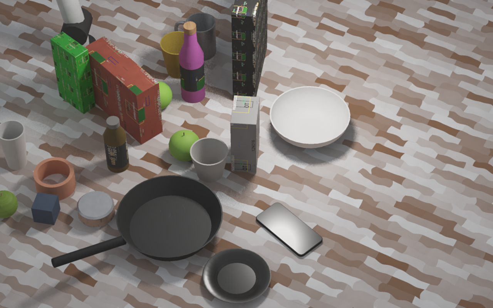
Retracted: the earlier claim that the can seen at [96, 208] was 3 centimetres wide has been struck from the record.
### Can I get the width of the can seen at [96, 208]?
~8 centimetres.

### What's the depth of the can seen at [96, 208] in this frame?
~276 centimetres.

